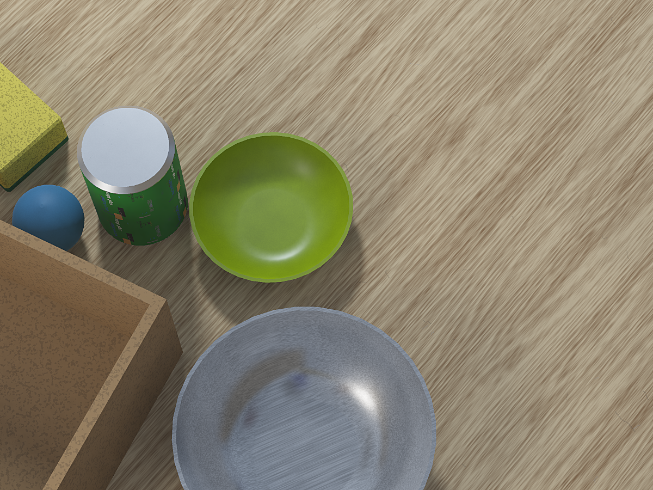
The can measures 7.2 centimeters across.
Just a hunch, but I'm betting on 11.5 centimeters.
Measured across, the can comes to 7.2 centimeters.
